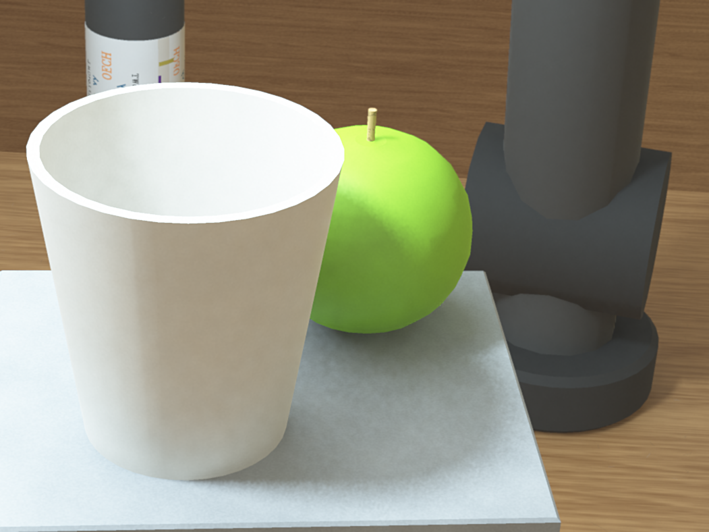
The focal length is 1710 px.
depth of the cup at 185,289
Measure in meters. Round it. Approximately 0.43 m
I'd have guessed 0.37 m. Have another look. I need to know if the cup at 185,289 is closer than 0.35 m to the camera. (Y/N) N
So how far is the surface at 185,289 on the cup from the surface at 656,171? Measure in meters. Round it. Approximately 0.46 m
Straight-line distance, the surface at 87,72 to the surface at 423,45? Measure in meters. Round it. Approximately 1.9 m
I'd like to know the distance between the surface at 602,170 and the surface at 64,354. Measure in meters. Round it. Approximately 0.37 m
